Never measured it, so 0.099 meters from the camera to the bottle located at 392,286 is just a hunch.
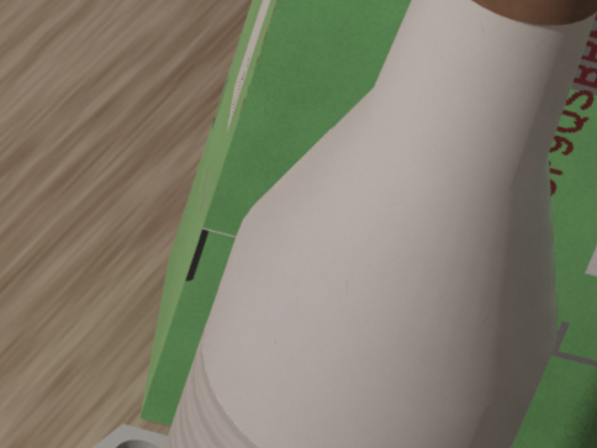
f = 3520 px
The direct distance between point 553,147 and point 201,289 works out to 0.086 meters.
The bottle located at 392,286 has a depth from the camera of 0.599 meters.
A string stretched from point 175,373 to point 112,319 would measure 0.037 meters.
